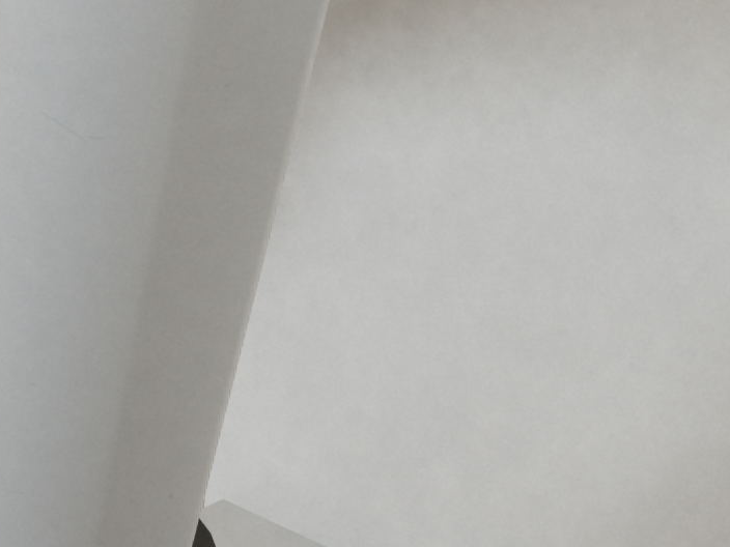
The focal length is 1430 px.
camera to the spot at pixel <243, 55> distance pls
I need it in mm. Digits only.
217
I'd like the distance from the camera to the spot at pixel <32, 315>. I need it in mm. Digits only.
247
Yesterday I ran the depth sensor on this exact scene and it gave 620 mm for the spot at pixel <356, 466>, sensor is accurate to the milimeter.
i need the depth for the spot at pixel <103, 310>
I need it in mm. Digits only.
242
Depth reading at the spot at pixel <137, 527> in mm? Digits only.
282
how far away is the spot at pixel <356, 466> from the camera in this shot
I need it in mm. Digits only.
620
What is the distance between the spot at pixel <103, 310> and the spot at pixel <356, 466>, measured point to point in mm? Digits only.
388
